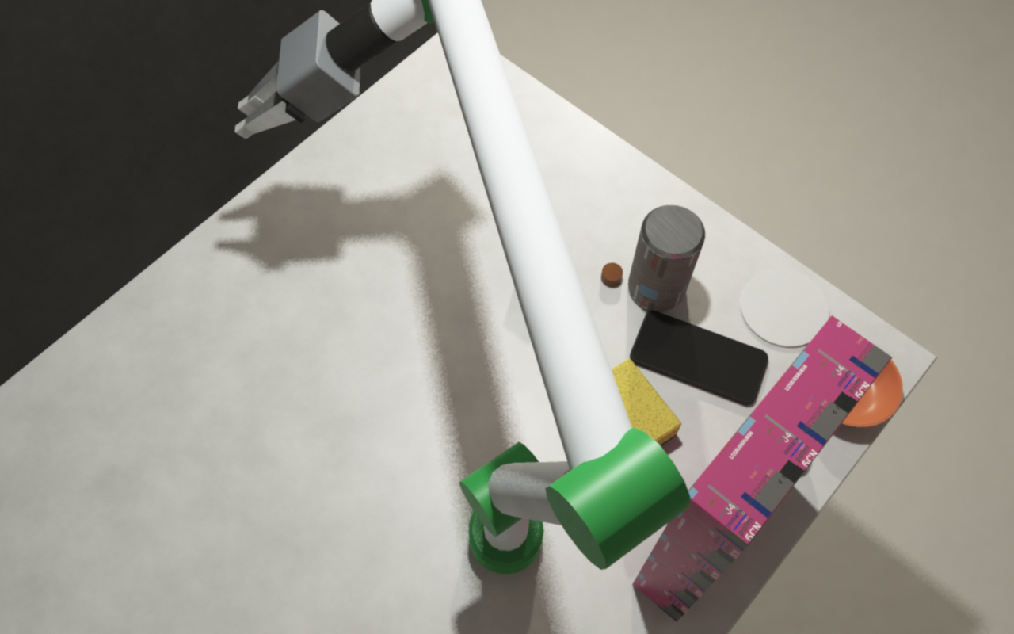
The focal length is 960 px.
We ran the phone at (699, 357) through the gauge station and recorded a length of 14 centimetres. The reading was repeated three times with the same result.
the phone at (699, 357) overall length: 14 centimetres.
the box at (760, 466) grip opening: 5.4 centimetres.
